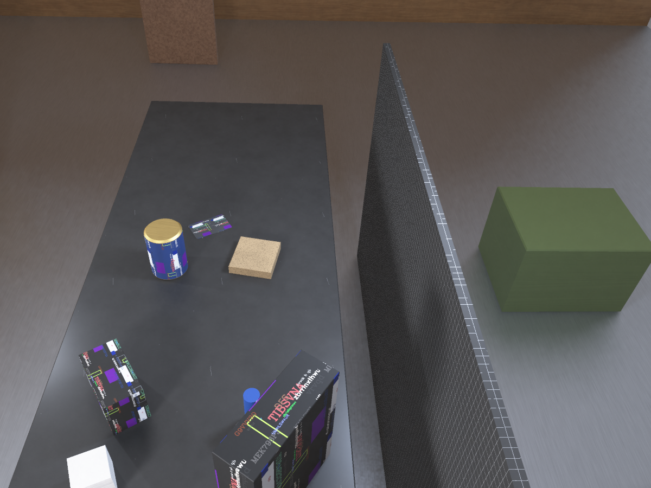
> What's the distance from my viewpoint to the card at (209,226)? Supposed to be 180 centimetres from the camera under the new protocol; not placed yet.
It's about 128.5 centimetres away.
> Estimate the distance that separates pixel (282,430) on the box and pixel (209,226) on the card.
Approximately 69.7 centimetres.
